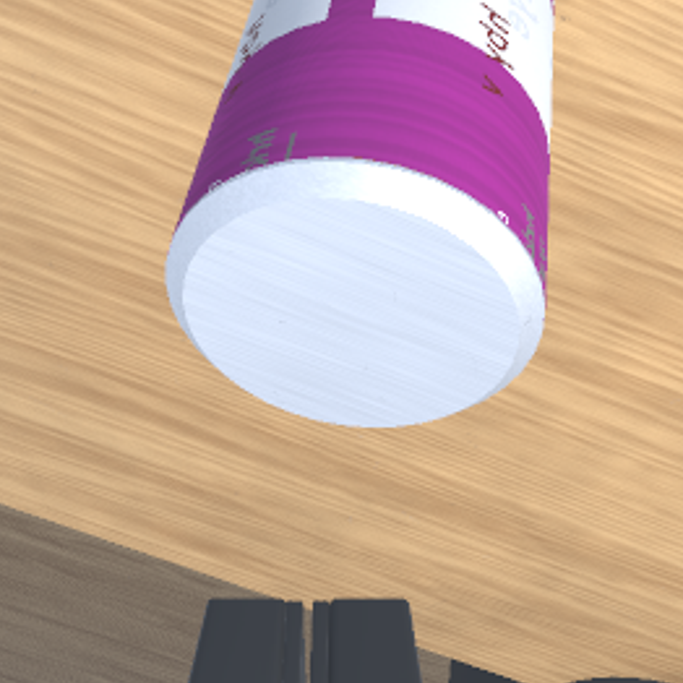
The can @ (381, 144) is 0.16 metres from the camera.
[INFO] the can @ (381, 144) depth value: 0.16 metres
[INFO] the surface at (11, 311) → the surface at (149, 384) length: 0.049 metres
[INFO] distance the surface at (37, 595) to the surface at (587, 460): 1.901 metres
